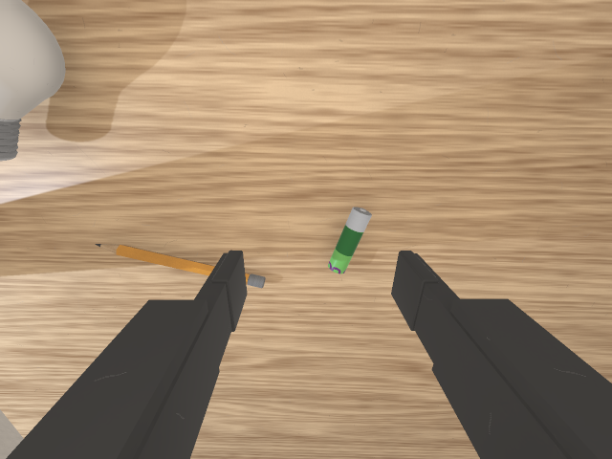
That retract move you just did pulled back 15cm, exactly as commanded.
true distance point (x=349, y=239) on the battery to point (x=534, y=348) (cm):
11.2
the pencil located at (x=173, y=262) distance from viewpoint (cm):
18.3
